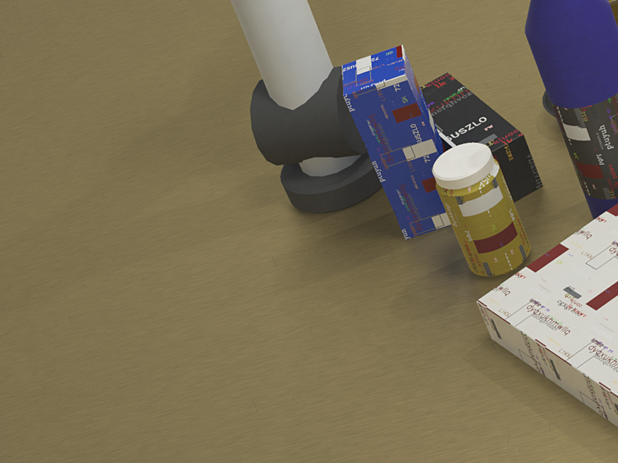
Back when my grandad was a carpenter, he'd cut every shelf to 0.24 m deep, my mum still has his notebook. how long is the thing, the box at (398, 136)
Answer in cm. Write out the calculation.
Depth ≈ 209.3 cm
Edges: (367, 57), (437, 229)
Apparent size = sqrt((437 - 367)^2 + (229 - 57)^2) = 186 px
Focal length ≈ 1940 px
Physical size = depth * apparent size / focal length = 209.3 * 186 / 1940 = 20.1 cm
